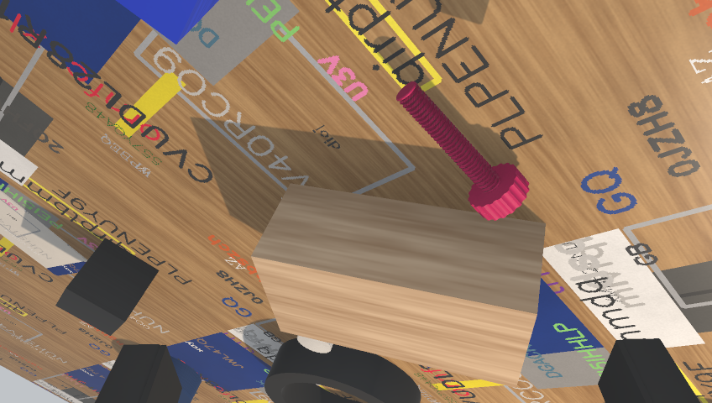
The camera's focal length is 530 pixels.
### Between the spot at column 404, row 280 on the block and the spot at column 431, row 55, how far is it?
It comes to 8 cm.

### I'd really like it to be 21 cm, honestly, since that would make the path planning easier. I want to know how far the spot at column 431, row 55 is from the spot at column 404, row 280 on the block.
Around 8 cm, point to point.

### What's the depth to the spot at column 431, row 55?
The camera is 16 cm from the spot at column 431, row 55.

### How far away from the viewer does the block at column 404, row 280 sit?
Maybe 18 cm.

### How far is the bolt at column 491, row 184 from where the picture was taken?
It's roughly 17 cm from the lens.

